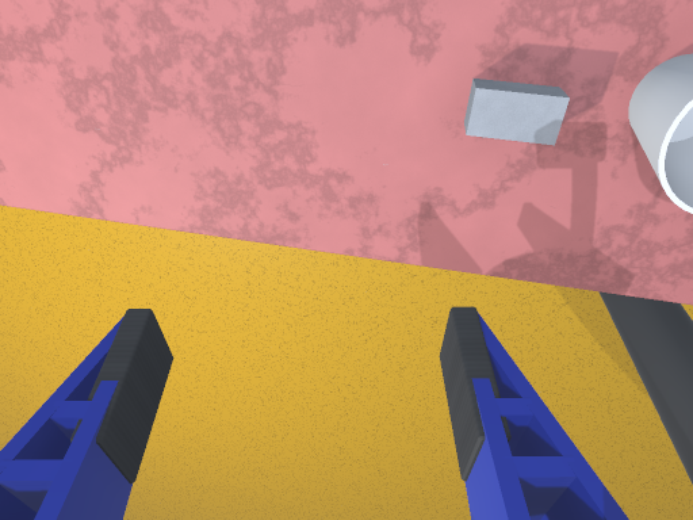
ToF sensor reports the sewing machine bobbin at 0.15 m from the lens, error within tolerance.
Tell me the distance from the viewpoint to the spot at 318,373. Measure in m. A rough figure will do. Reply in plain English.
Roughly 1.43 m.

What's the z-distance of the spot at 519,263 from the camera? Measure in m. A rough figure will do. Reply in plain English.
I'd estimate 0.4 m.

